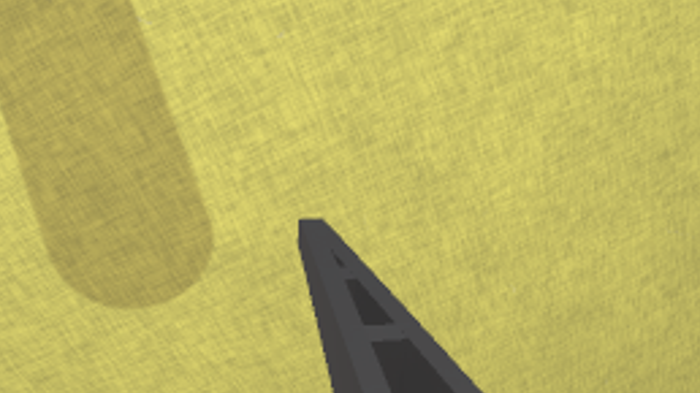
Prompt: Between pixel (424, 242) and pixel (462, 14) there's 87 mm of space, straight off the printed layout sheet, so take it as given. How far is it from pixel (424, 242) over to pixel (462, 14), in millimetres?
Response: 87

